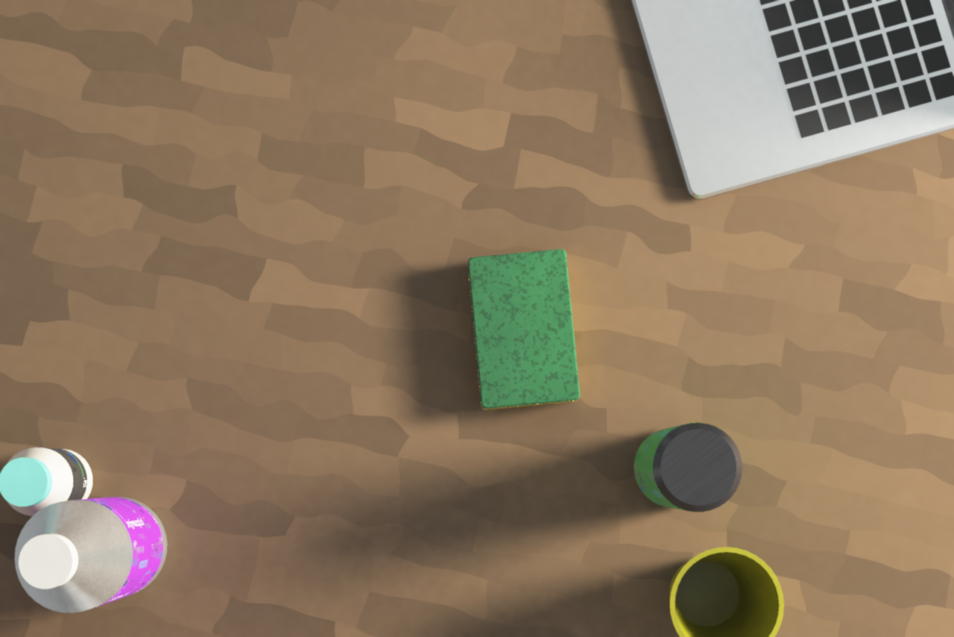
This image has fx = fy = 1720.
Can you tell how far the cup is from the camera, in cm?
113.8
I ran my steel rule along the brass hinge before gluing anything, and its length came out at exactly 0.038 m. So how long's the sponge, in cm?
10.1
